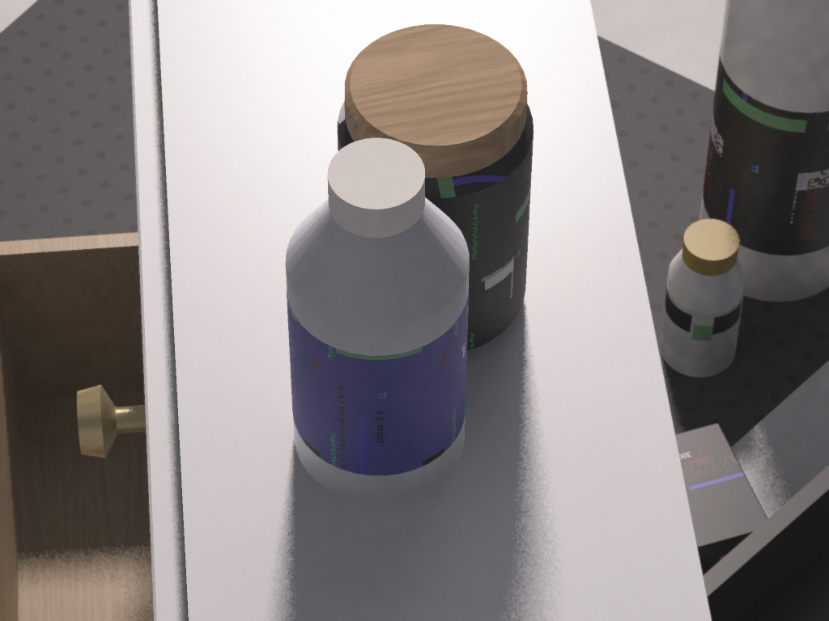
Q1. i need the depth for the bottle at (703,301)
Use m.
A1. around 1.51m

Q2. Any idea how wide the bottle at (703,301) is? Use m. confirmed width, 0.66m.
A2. 0.66m can't be right. It looks like about 0.04m.

